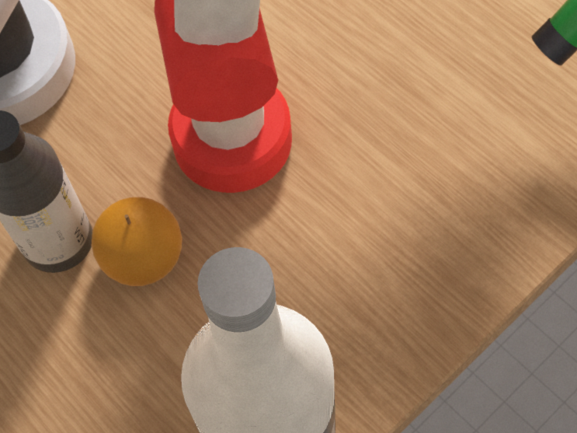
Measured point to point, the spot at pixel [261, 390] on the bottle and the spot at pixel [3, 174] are 26 centimeters apart.
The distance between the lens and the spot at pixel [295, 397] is 47 centimeters.
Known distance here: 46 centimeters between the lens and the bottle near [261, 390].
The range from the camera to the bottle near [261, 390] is 46 centimeters.
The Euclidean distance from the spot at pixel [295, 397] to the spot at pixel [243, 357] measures 5 centimeters.
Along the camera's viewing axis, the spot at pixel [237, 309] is 40 centimeters out.
